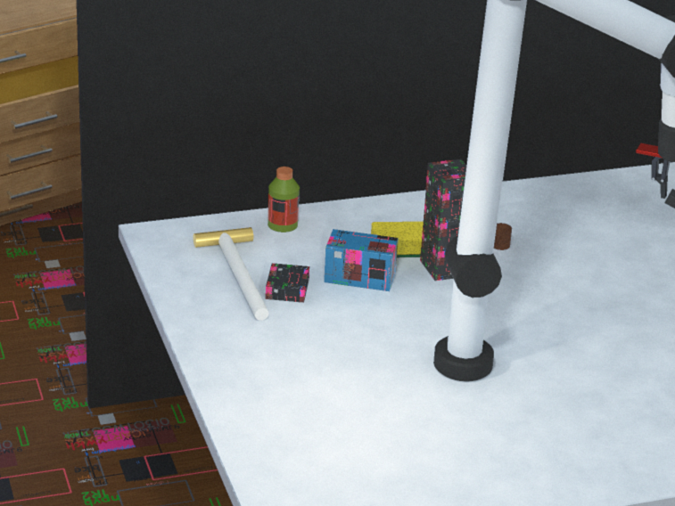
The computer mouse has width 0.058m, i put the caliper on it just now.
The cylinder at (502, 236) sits 3.3m from the camera.
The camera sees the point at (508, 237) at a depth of 3.3m.
